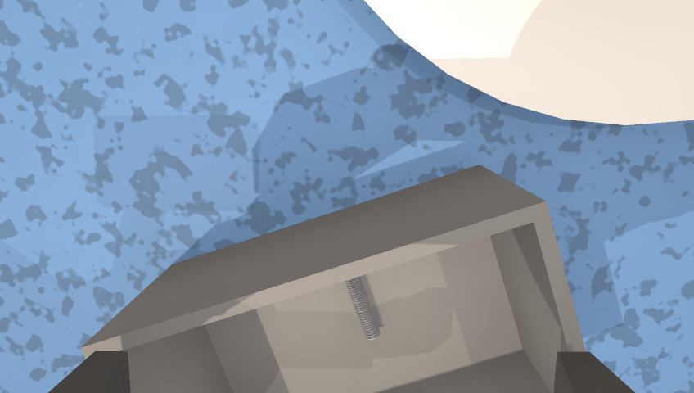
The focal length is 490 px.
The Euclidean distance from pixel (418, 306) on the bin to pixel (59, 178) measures 14.8 cm.
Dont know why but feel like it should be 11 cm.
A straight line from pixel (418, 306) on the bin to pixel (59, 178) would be 14.8 cm long.
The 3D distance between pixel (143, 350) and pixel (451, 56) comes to 13.5 cm.
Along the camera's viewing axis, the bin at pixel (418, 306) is 19.3 cm out.
